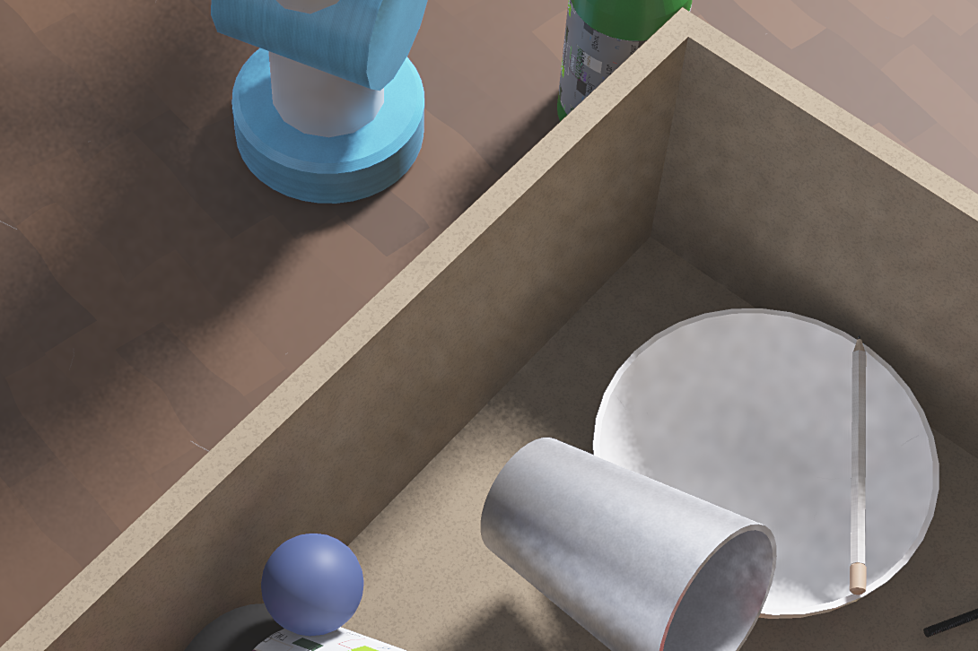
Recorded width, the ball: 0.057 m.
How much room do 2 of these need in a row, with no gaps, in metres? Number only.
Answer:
0.114
